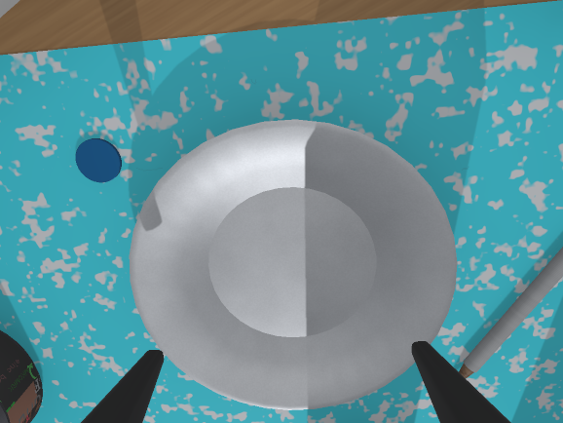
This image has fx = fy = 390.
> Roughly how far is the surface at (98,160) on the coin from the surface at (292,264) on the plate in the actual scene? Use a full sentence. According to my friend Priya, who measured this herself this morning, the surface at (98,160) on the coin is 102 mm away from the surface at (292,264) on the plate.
A string stretched from the surface at (98,160) on the coin to the surface at (292,264) on the plate would measure 102 mm.
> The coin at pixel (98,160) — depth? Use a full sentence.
Relative to the camera, the coin at pixel (98,160) sits at a depth of 180 mm.
